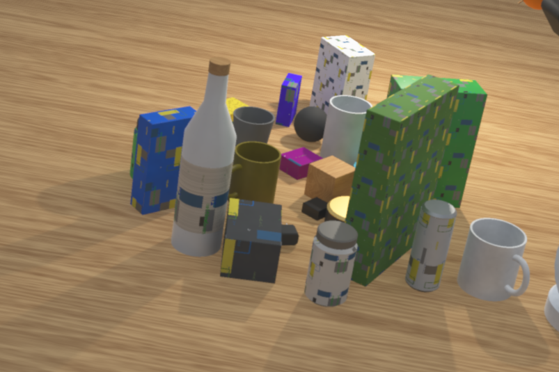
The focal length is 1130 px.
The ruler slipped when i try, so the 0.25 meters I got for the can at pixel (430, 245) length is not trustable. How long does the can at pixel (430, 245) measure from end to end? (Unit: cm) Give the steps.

Distance from the camera: about 166.6 cm
Opposite edges: (419, 290), (441, 200)
Size in the image = sqrt((441 - 419)^2 + (290 - 200)^2) = 93 px
Actual size = distance from the camera * size in the image / focal length = 166.6 * 93 / 1130 = 13.7 cm
